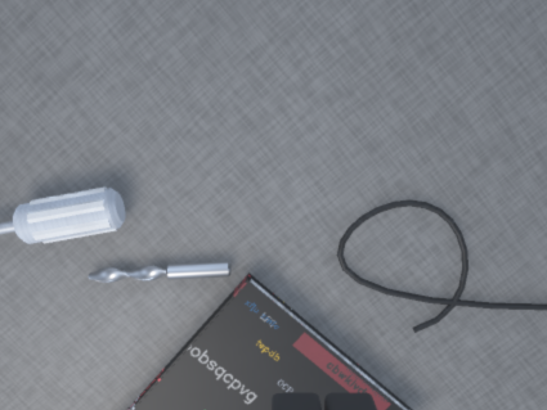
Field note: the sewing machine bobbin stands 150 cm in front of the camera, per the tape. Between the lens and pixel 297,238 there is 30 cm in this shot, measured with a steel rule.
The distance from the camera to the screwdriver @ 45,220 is 27.8 cm.
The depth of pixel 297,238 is 30 cm.
